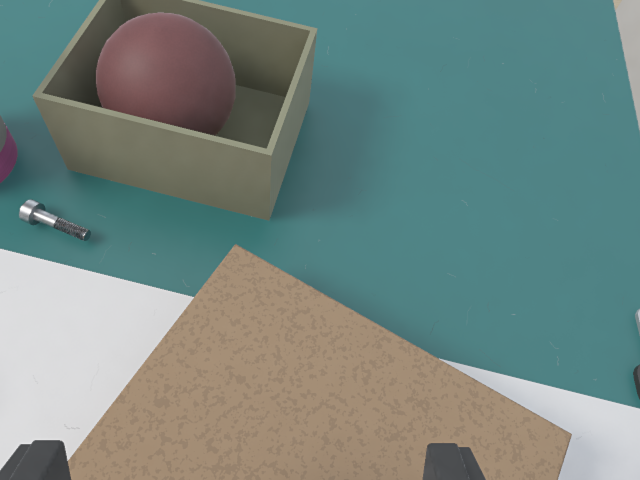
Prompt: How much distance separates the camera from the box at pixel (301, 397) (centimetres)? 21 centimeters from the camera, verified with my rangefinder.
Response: The camera is 21 cm from the box at pixel (301, 397).

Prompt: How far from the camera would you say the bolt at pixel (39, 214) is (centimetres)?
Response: That's 27.1 cm.

